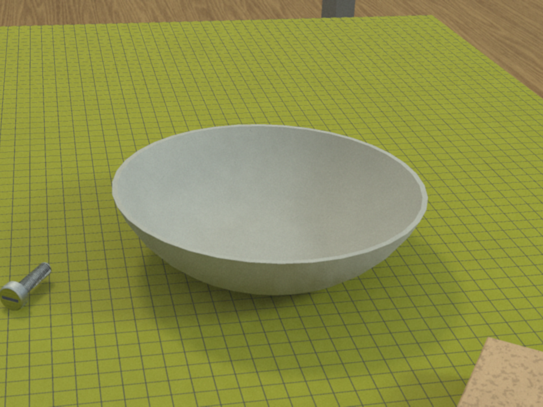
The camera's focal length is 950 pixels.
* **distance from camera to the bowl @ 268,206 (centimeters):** 62.2
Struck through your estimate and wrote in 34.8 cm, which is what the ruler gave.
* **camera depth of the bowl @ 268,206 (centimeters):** 34.8
